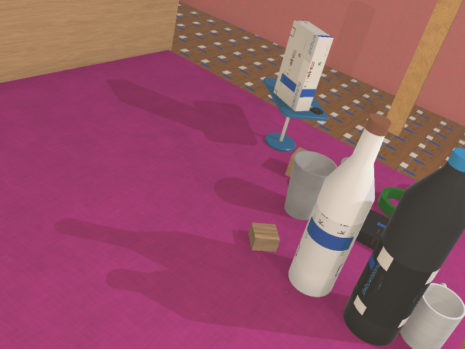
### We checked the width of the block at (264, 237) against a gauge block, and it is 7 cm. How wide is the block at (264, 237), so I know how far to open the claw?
7 cm

